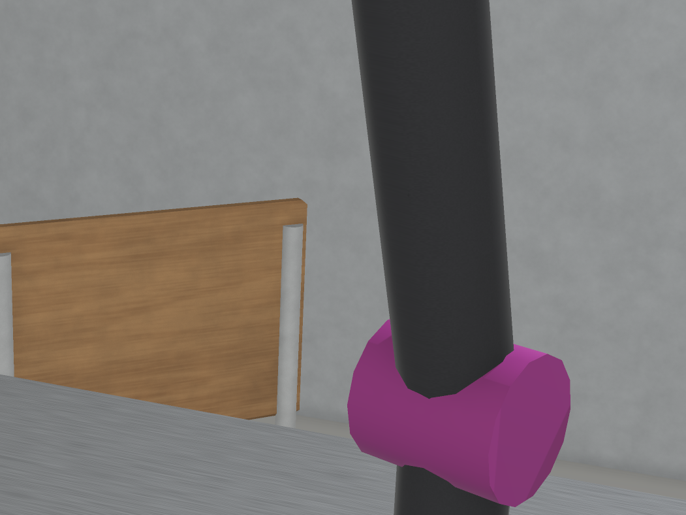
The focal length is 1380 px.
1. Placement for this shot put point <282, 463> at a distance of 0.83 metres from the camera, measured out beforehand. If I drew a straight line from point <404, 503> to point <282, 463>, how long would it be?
0.287 metres
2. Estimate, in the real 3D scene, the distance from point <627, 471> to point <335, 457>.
2.292 metres
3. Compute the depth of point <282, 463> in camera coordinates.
0.83 metres
